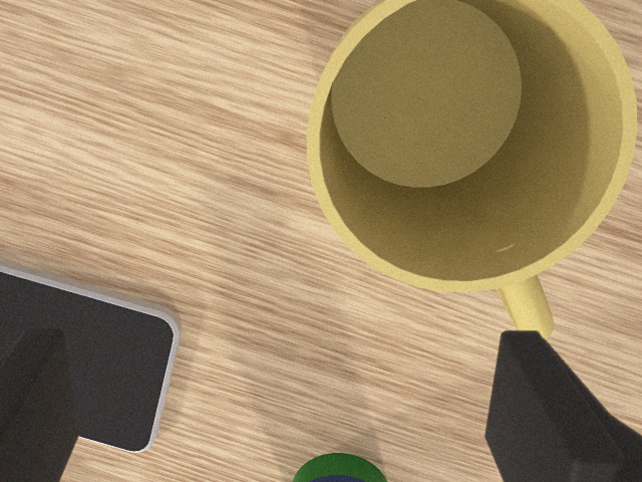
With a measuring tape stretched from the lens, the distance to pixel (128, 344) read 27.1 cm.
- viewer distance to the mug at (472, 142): 24.1 cm.
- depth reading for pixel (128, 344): 27.1 cm.
